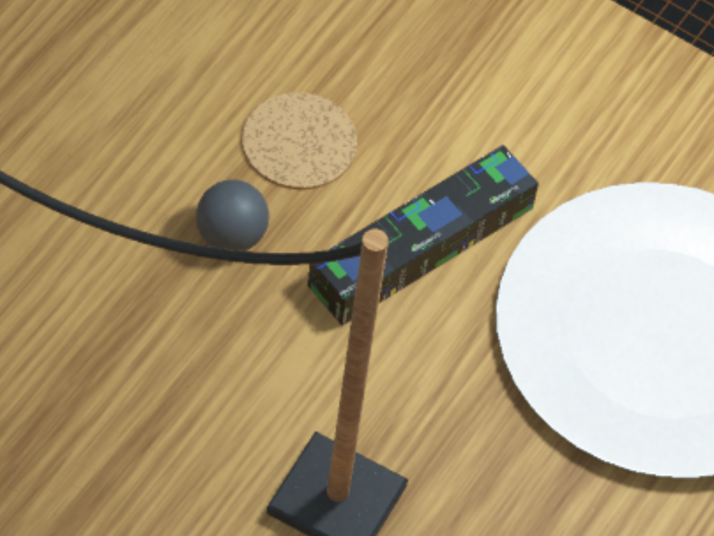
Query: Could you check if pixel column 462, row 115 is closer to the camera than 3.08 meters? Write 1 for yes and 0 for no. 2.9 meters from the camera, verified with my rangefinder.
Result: 1
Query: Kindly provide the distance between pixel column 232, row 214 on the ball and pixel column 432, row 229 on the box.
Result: 0.19 meters
